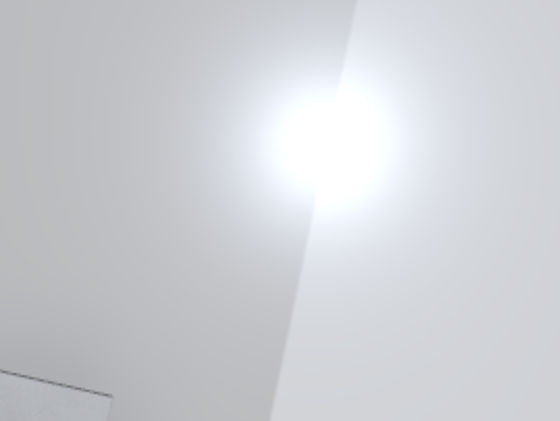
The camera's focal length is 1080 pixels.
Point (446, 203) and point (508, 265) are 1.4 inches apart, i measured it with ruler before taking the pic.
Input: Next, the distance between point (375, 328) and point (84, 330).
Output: 4.3 inches
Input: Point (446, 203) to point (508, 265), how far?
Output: I get 1.4 inches.
